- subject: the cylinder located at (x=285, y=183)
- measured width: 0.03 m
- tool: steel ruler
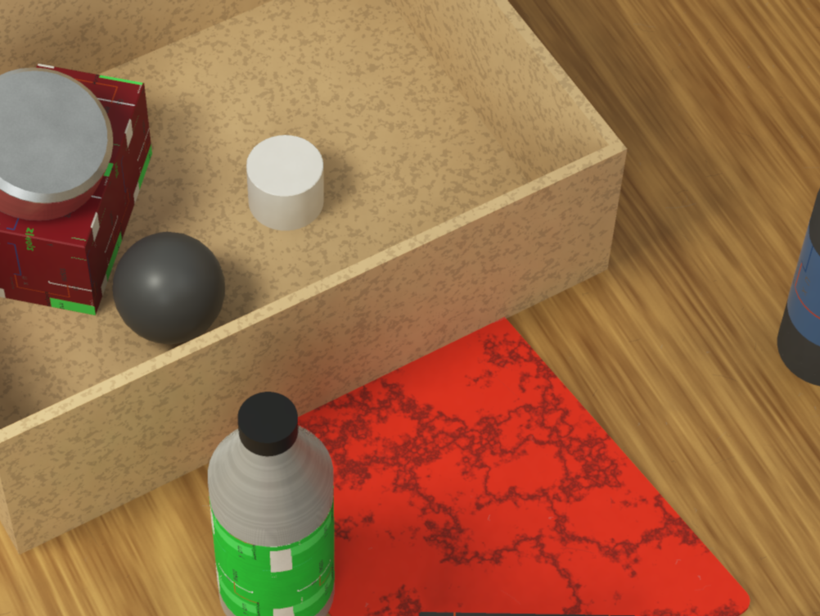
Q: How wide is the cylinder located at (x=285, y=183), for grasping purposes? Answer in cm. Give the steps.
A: True size ≈ 3.0 cm, as given
Answer: 3.0 cm
